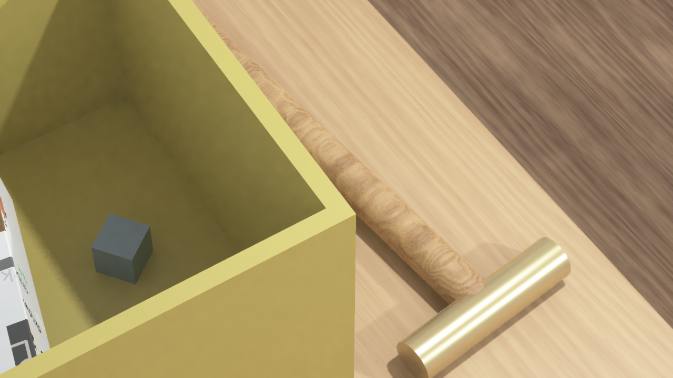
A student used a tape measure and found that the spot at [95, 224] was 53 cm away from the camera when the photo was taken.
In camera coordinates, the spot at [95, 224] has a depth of 53 cm.
